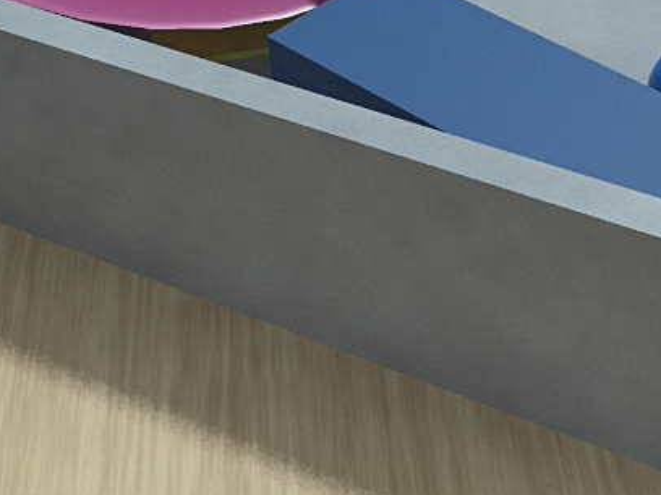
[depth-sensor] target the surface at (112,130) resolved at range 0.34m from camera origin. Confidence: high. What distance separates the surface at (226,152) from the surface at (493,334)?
Straight line: 0.07m.
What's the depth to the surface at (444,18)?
That's 0.375m.
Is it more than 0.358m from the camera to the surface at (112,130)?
nope
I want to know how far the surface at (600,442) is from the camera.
That's 0.32m.
